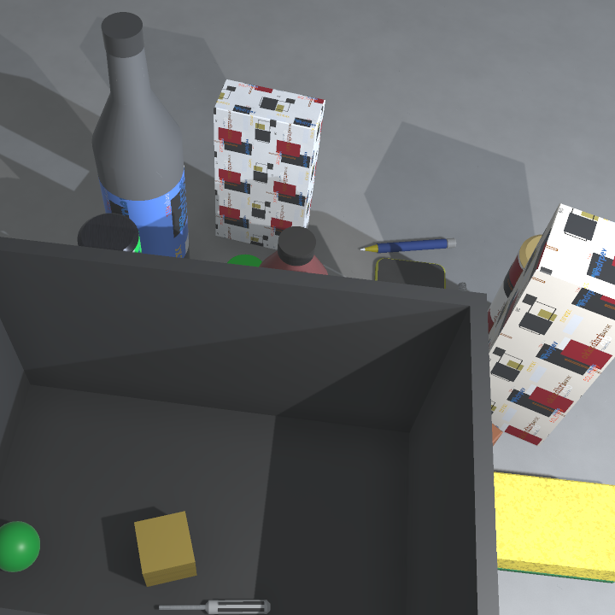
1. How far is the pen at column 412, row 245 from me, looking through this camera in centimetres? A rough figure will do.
Depth: 84 cm.
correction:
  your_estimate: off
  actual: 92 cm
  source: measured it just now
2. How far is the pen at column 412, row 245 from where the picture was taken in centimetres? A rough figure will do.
92 cm, going by the figure you gave.
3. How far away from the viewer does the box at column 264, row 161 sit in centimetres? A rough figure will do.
81 cm from the camera.
